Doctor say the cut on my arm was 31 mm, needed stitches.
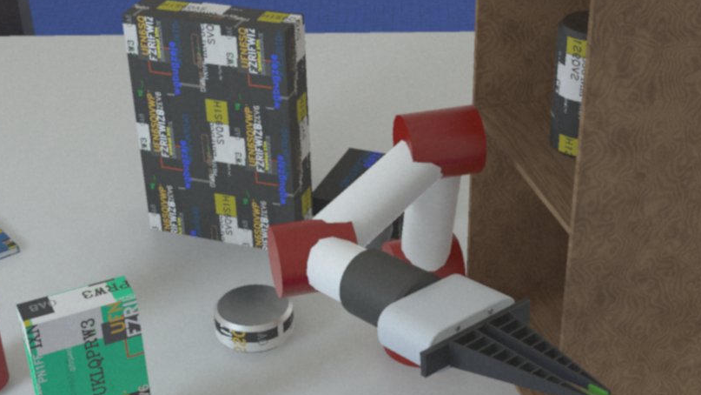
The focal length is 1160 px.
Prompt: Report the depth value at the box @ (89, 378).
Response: 1021 mm

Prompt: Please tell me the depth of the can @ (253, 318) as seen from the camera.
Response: 1215 mm

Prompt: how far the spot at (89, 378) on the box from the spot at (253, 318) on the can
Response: 236 mm

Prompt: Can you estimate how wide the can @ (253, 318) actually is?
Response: 82 mm

